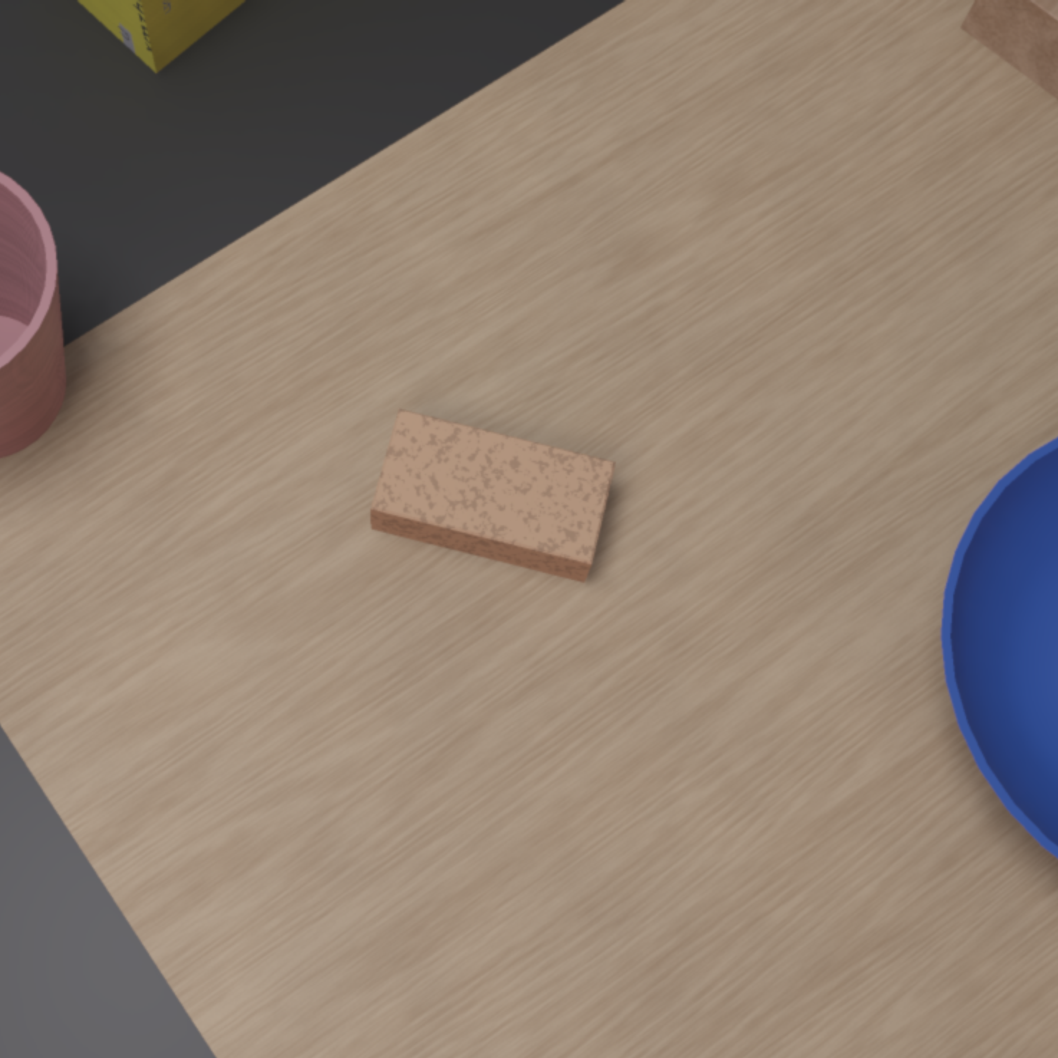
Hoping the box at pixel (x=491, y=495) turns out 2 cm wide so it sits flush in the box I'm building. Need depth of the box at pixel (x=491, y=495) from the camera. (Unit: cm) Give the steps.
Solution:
Real span ≈ 4.0 cm
Opposite edges: (476, 554), (506, 435)
Span in pixels = √((506 - 476)² + (554 - 435)²) = 123 px
Focal length ≈ 1730 px
Distance from the camera = focal length · real span / span in pixels = 1730 · 4.0 / 123 = 56.3 cm
